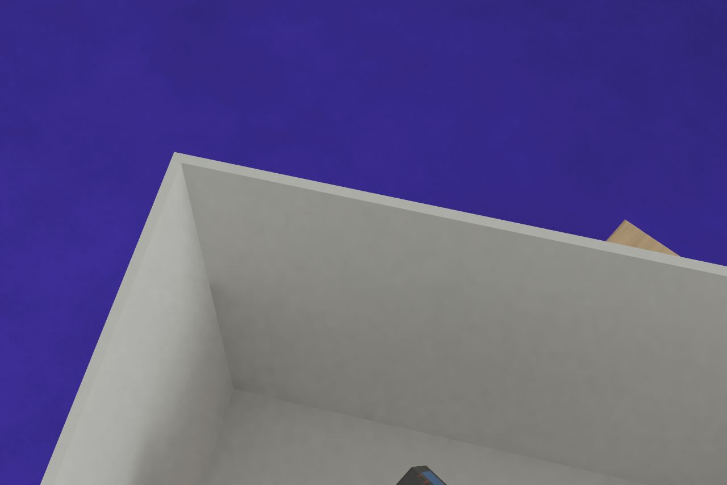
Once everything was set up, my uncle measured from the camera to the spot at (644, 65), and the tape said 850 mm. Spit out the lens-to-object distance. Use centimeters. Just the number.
85
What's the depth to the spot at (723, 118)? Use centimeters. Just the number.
82.5
